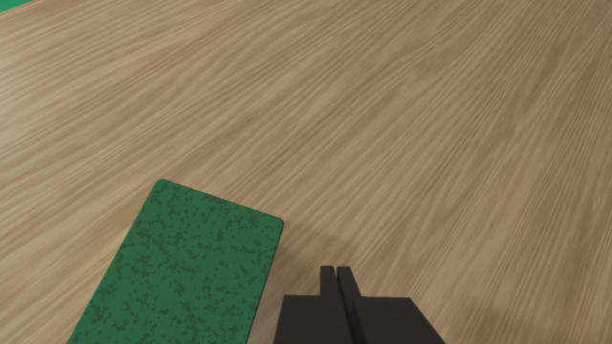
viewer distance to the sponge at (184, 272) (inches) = 7
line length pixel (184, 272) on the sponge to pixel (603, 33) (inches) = 21
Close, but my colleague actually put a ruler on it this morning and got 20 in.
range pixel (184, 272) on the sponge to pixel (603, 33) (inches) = 20
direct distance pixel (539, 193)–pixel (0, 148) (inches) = 14
